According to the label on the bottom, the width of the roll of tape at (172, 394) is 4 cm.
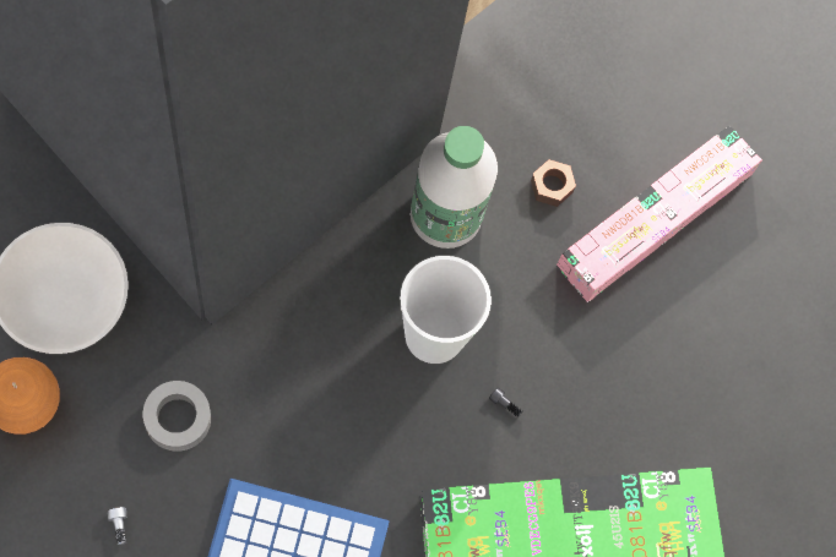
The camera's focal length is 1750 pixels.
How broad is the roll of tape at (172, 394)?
4 cm
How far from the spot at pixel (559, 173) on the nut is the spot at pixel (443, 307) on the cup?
around 12 cm
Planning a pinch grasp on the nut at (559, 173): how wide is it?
around 3 cm
